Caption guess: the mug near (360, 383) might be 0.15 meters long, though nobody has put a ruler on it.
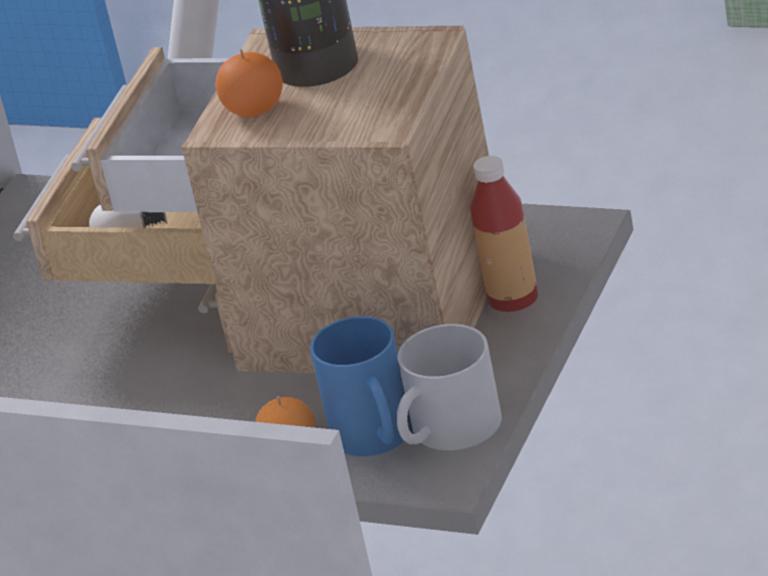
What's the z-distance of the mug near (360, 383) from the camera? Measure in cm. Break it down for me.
Actual span ≈ 13.8 cm
Edge pixels: (346, 318), (376, 453)
Apparent span = √((376 - 346)² + (453 - 318)²) = 138 px
Focal length ≈ 2880 px
Distance = focal length · actual span / apparent span = 2880 · 13.8 / 138 = 288.0 cm
